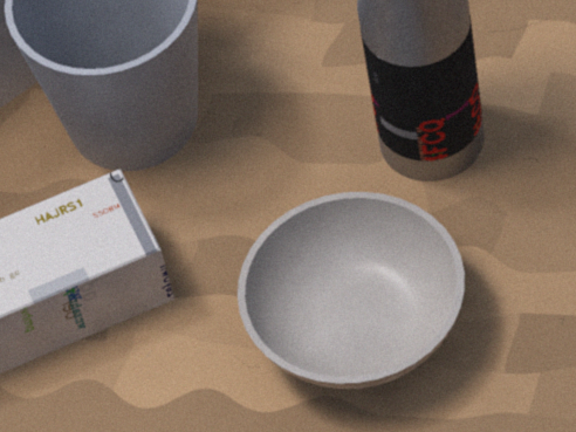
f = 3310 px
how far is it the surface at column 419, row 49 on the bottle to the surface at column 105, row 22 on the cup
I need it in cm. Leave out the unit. 17
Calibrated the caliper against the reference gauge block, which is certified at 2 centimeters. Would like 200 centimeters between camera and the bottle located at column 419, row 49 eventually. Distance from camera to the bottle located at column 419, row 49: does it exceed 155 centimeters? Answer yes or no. No.
